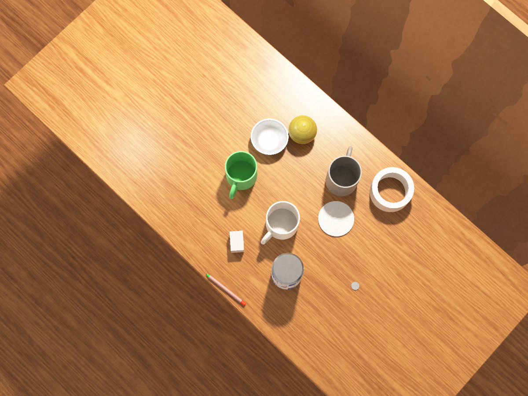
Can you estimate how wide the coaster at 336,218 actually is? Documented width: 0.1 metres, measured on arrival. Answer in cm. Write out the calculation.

True size: about 10.0 cm (as stated)
Answer: 10.0 cm
